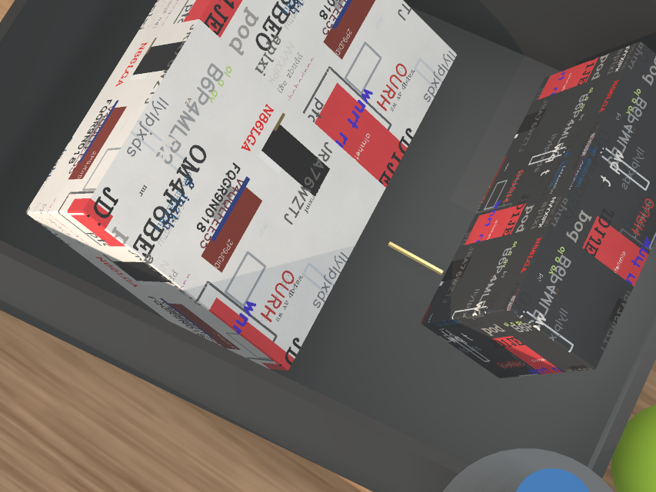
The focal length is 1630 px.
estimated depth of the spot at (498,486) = 65 cm
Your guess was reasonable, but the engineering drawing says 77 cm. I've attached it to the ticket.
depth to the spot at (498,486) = 77 cm
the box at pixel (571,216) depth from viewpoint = 102 cm
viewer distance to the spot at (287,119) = 106 cm
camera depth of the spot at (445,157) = 118 cm
